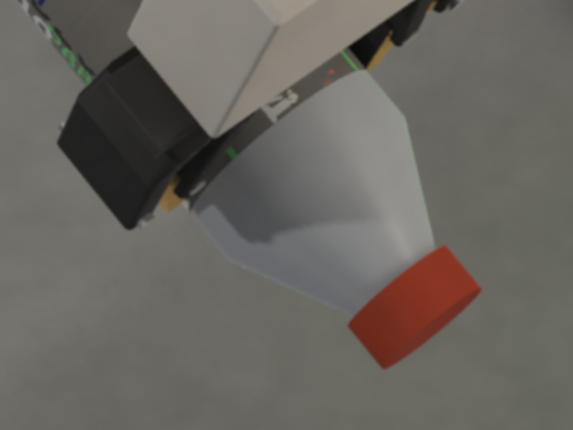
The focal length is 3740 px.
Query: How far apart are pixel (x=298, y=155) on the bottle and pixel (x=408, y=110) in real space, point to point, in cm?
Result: 145.1 centimeters
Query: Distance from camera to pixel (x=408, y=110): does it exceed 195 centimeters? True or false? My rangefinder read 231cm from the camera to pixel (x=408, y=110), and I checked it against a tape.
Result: true
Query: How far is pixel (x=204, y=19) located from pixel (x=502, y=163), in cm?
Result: 150.2 centimeters
